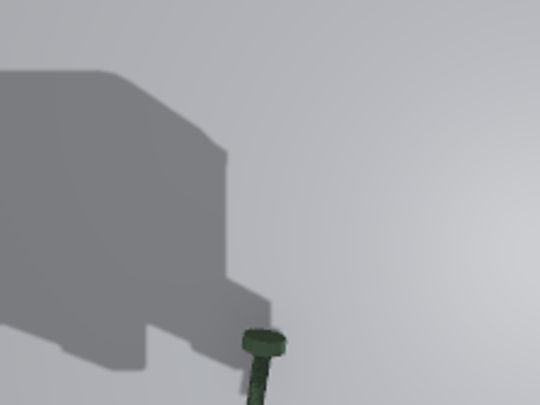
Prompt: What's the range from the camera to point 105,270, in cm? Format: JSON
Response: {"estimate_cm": 21.5}

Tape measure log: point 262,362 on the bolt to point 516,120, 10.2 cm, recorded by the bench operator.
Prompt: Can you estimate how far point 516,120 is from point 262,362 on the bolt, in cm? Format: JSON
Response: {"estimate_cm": 10.2}

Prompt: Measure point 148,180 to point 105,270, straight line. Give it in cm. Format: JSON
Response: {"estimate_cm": 3}

